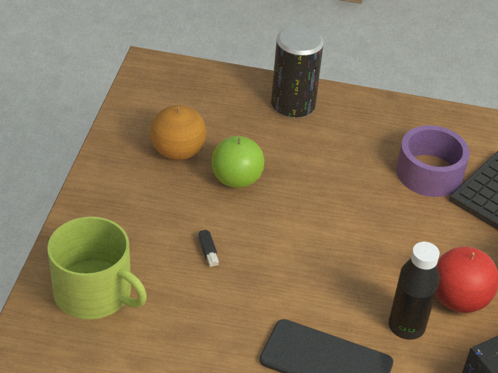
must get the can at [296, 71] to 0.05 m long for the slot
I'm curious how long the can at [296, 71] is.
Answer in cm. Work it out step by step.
Depth ~ 142.9 cm
Endpoints: (291, 117), (301, 26)
Span in the image = sqrt((301 - 291)**2 + (117 - 26)**2) = 92 px
Focal length ~ 1000 px
True span = depth * span in the image / focal length = 142.9 * 92 / 1000 = 13.1 cm
